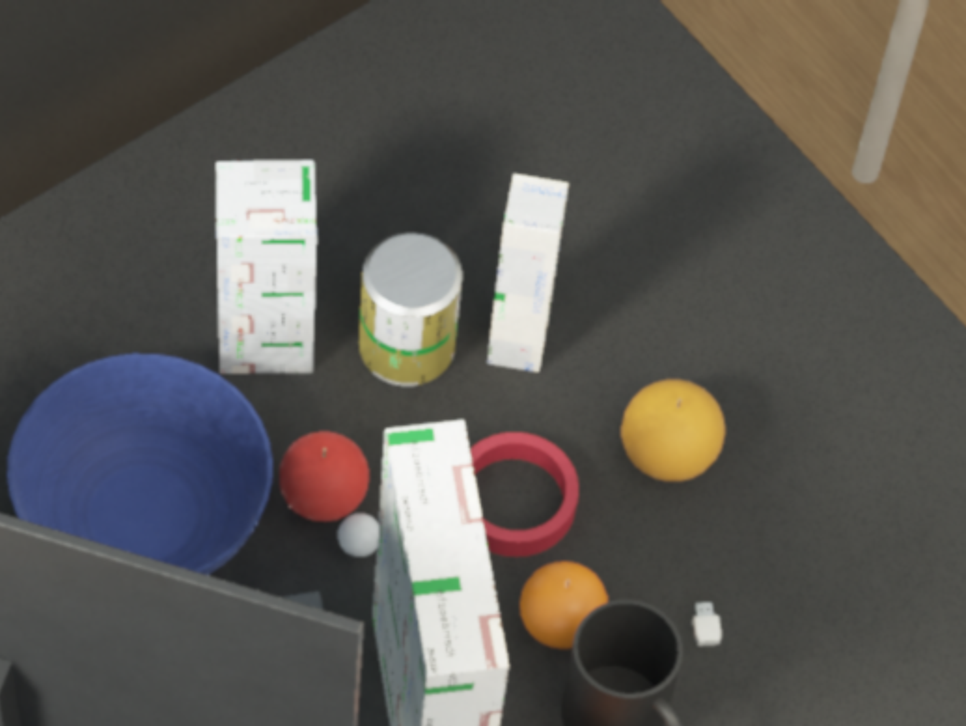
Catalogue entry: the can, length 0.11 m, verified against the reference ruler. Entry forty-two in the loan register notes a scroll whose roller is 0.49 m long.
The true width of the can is 0.06 m.
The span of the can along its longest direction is 0.11 m.
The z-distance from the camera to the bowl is 2.32 m.
